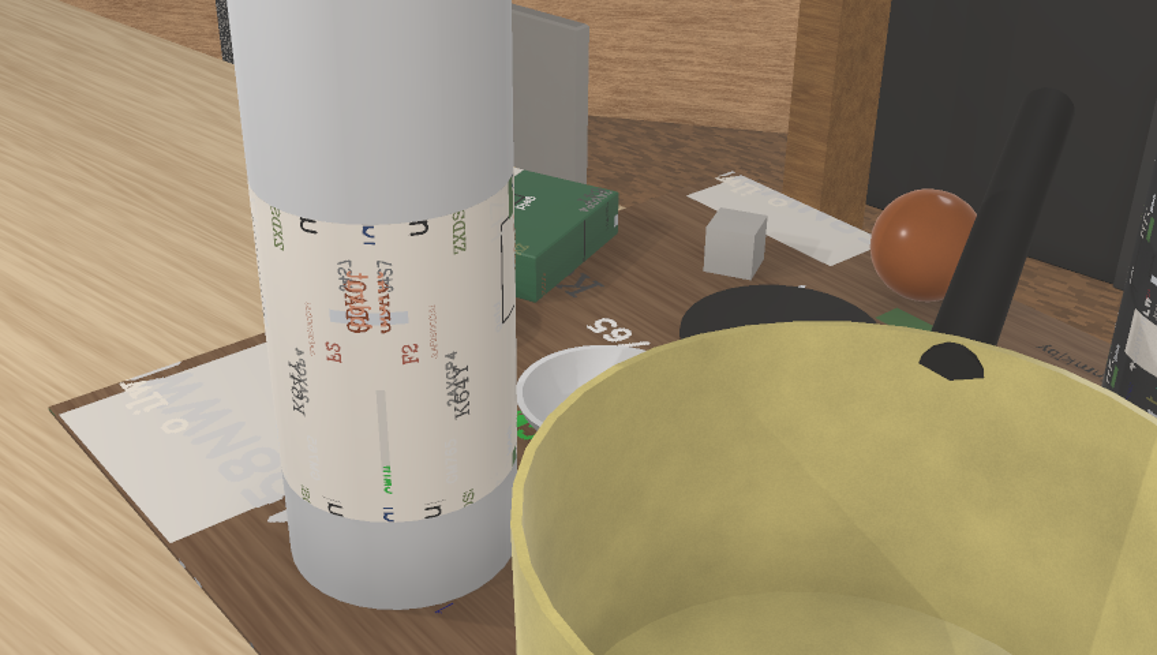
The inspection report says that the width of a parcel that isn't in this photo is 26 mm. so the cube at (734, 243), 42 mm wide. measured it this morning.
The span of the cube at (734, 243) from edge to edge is 42 mm.
